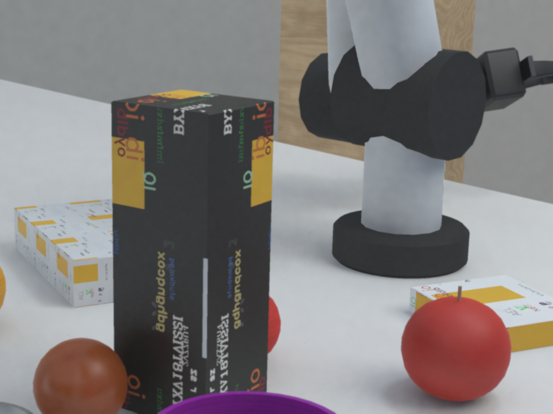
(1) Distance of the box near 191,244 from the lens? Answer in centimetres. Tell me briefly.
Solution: 62.9cm.
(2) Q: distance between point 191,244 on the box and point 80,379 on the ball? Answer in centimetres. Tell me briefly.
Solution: Looks like 10.1cm.
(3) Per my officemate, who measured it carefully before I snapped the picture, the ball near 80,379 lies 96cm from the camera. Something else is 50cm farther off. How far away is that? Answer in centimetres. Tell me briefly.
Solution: That would be 146cm.
